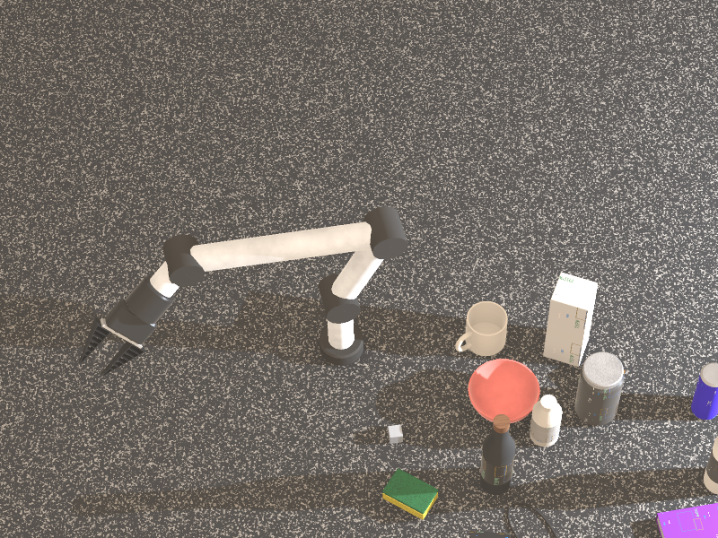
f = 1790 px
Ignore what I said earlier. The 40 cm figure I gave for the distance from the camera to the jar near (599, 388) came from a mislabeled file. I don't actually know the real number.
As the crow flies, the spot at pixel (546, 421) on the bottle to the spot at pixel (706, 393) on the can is 31 cm.
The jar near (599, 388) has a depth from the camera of 333 cm.
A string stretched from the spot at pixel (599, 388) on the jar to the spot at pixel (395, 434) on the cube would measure 40 cm.
